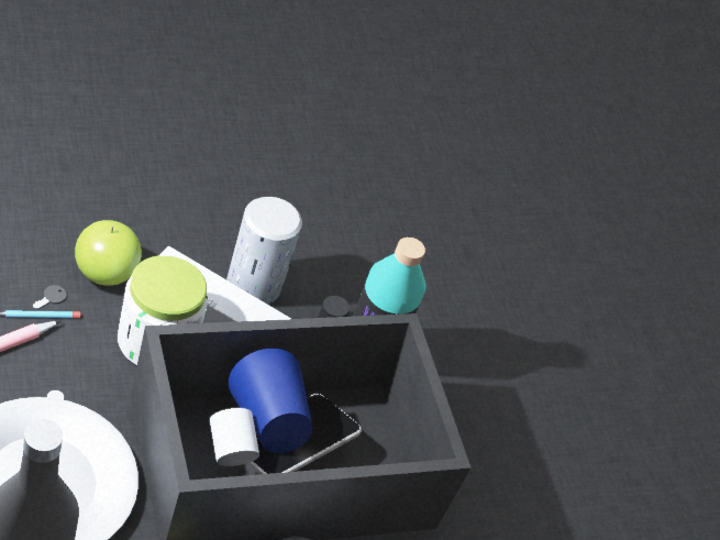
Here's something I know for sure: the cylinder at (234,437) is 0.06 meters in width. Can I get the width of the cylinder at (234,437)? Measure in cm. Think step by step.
Physical span = 6.0 cm (as stated)
There's nothing to calculate: the width is 6.0 cm.
